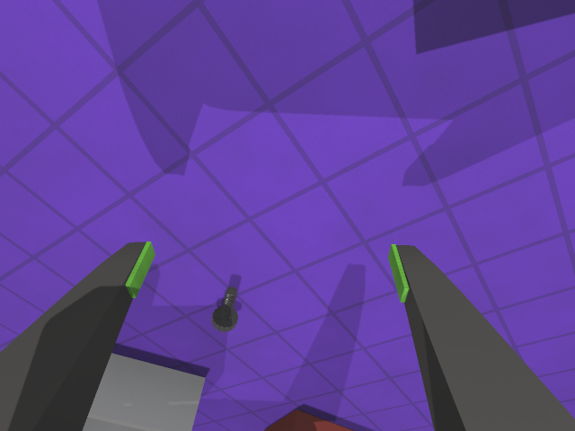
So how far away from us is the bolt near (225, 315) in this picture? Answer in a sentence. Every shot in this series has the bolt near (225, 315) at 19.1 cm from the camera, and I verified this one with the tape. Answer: The distance between the lens and the bolt near (225, 315) is 19.1 cm.
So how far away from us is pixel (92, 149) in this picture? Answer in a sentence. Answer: Measured from the camera, pixel (92, 149) is 14.6 cm away.
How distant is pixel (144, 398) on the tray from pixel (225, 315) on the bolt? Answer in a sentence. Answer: The 3D distance between pixel (225, 315) on the bolt and pixel (144, 398) on the tray comes to 9.5 cm.
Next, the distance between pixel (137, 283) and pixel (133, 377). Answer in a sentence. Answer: The Euclidean distance from pixel (137, 283) to pixel (133, 377) measures 15.2 cm.
